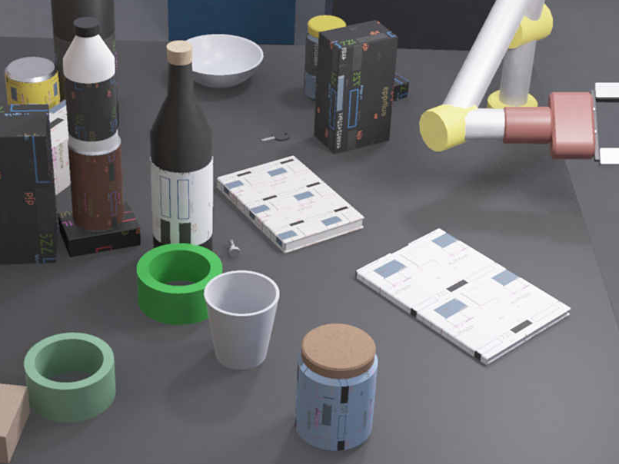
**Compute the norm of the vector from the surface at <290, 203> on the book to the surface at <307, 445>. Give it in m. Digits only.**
0.46

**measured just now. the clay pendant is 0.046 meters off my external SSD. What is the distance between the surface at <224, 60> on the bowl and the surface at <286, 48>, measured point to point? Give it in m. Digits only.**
0.12

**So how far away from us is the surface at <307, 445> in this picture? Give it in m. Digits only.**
1.47

